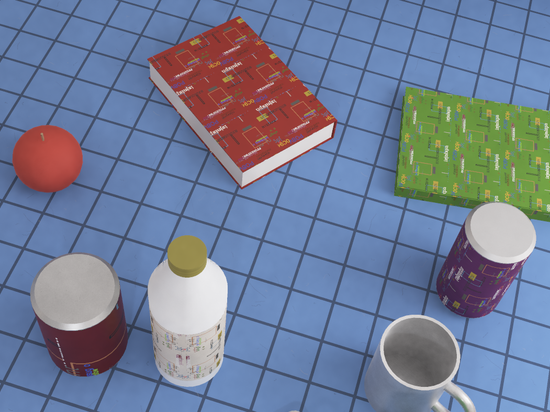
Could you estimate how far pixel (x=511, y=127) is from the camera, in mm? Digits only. 983
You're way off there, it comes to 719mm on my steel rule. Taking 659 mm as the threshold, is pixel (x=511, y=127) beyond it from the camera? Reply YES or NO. YES
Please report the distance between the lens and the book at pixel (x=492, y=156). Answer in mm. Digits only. 701
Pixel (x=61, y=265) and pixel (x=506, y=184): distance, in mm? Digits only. 352
